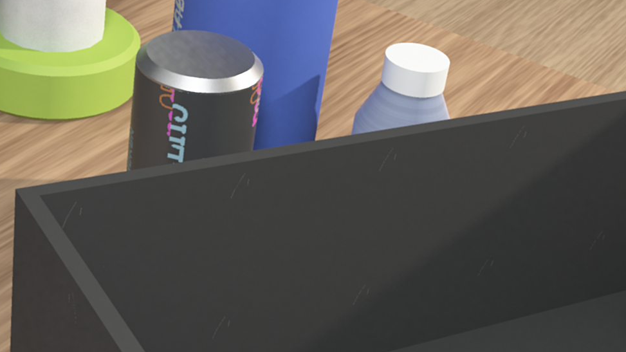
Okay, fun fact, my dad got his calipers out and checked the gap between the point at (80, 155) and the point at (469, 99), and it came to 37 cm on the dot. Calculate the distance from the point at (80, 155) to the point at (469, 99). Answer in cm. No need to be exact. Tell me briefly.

37 cm

